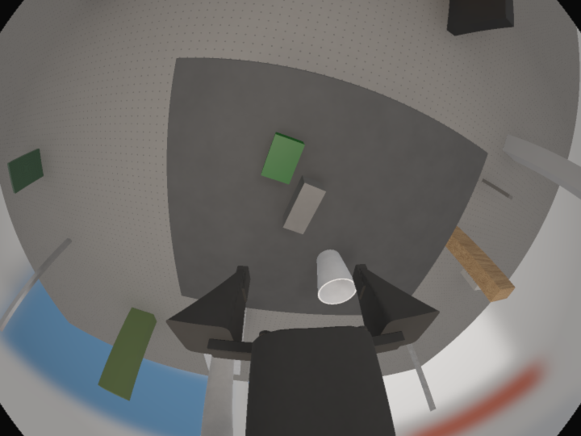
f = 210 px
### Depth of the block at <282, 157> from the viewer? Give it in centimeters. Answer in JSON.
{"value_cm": 34.7}

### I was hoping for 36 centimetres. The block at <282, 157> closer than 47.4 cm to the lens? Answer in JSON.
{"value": true}

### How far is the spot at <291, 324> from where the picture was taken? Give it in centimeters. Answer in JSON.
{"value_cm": 221.5}

